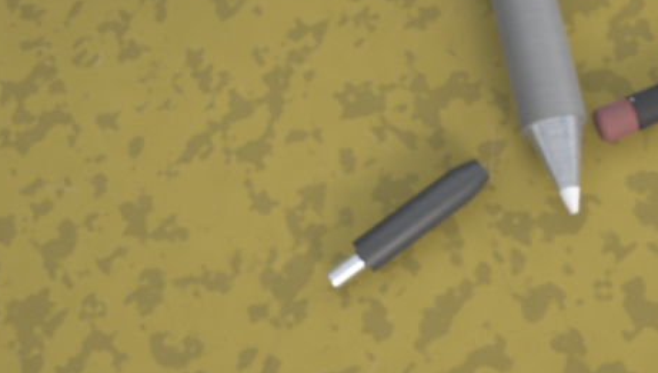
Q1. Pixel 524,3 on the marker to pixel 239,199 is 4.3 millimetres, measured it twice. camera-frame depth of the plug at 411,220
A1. about 220 millimetres

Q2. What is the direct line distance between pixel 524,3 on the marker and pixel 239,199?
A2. 4.3 millimetres can't be right. It looks like about 97 millimetres.

